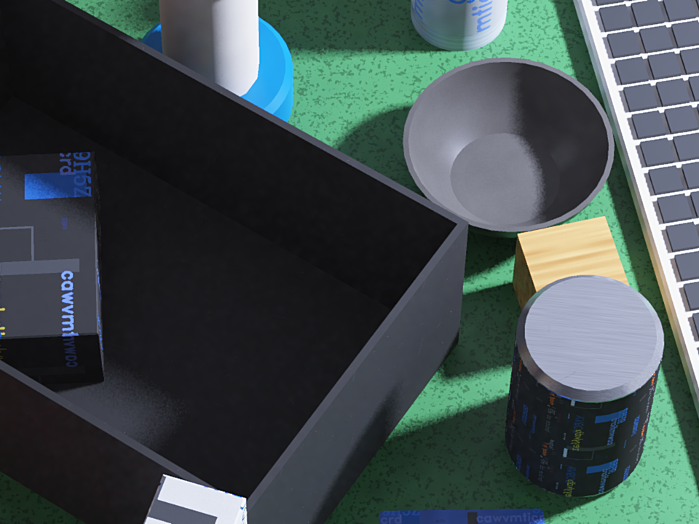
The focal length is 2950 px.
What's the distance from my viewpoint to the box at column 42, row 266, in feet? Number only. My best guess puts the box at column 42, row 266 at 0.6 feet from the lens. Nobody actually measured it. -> 5.1
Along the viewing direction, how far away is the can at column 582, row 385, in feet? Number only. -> 4.8
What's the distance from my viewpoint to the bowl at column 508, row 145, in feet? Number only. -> 5.5
